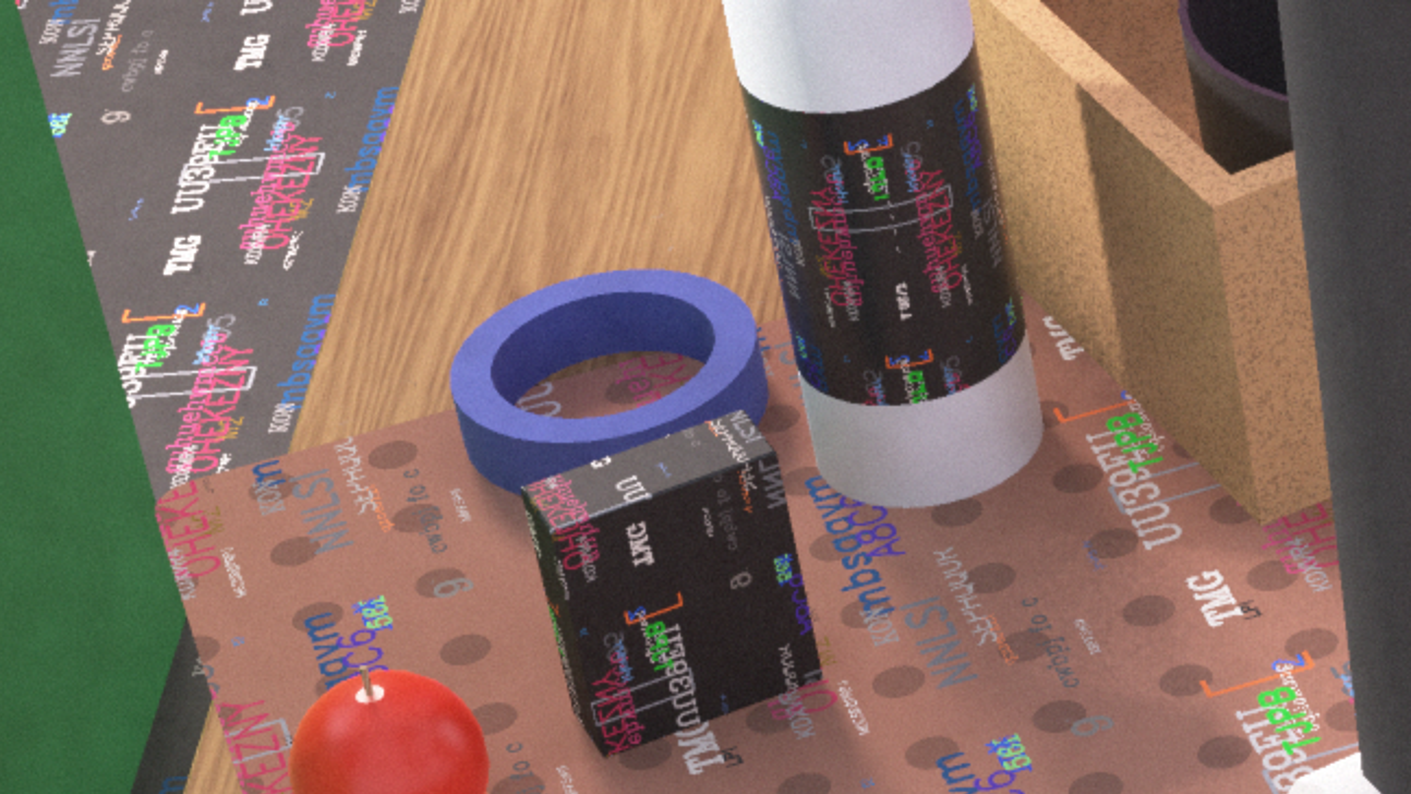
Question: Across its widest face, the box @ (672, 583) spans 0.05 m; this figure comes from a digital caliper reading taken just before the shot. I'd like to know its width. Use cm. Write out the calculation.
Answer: Actual size ~ 5.0 cm (from the question)
No estimate is needed, so the answer is 5.0 cm.
